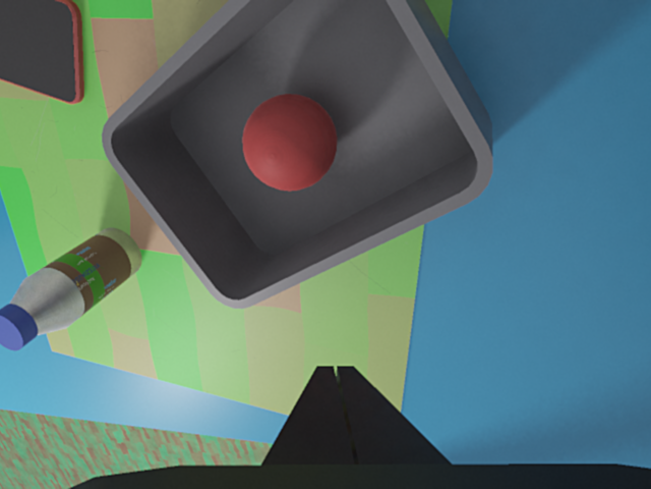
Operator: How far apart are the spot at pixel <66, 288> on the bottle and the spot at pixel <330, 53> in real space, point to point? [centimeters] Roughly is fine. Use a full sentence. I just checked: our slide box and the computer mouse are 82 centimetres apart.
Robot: The spot at pixel <66, 288> on the bottle and the spot at pixel <330, 53> are 24 centimetres apart.
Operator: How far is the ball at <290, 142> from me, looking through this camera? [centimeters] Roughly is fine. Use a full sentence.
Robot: Relative to the camera, the ball at <290, 142> sits at a depth of 26 centimetres.
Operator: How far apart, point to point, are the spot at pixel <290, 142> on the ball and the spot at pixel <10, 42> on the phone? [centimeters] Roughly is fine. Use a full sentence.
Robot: The straight-line distance between the spot at pixel <290, 142> on the ball and the spot at pixel <10, 42> on the phone is 25 centimetres.
